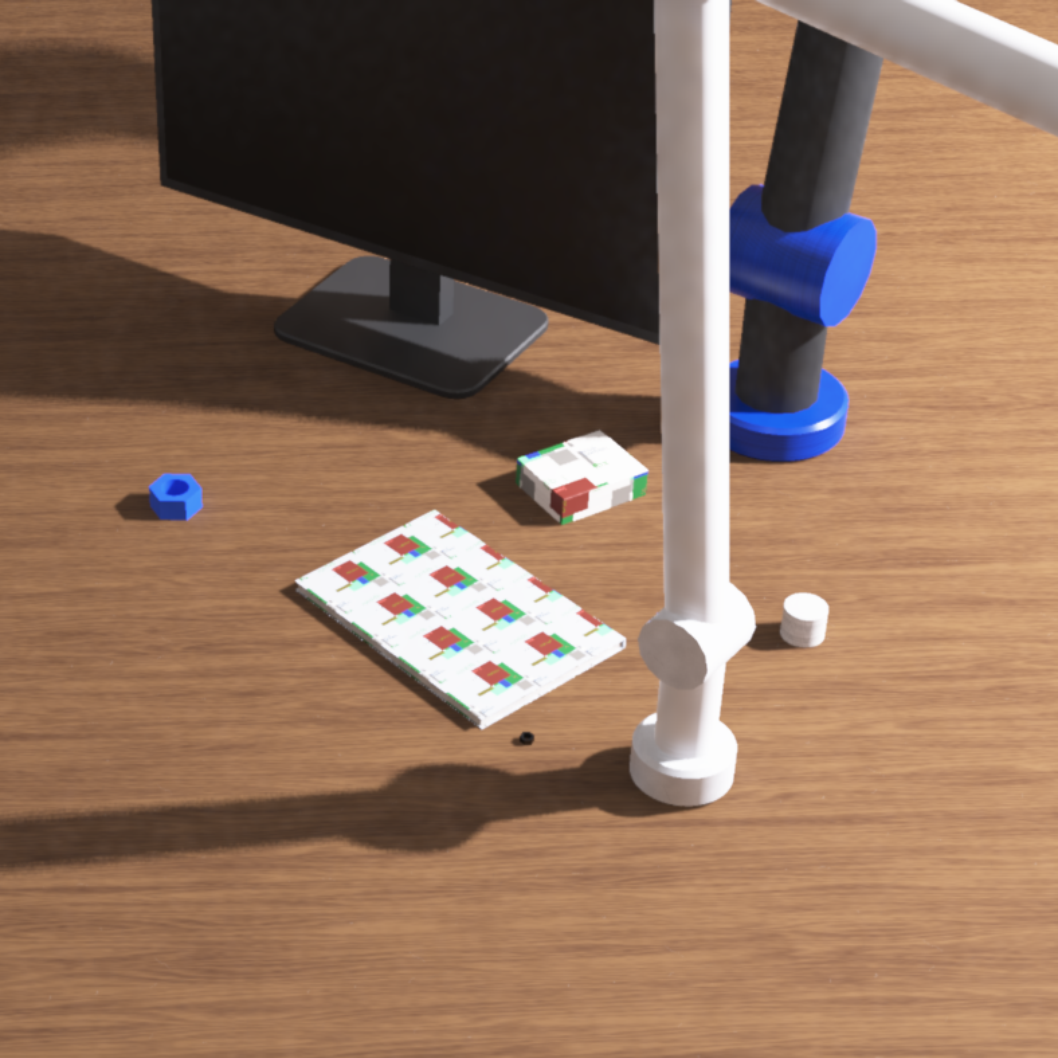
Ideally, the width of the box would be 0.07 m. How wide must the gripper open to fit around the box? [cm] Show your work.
Distance from the camera ≈ 207.7 cm
Edge pixels: (530, 495), (633, 458)
Size in the image = √((633 - 530)² + (495 - 458)²) = 109 px
Focal length ≈ 2460 px
Physical size = distance from the camera × size in the image / focal length = 207.7 × 109 / 2460 = 9.2 cm
